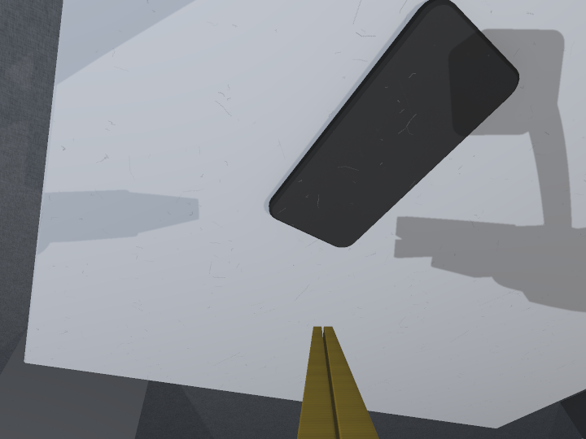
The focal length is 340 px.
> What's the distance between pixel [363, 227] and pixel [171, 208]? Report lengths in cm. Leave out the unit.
13.1
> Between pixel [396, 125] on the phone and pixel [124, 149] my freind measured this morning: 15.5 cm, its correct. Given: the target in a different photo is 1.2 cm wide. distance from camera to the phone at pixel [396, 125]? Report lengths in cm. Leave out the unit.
19
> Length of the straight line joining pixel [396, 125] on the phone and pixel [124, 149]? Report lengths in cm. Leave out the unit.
15.5
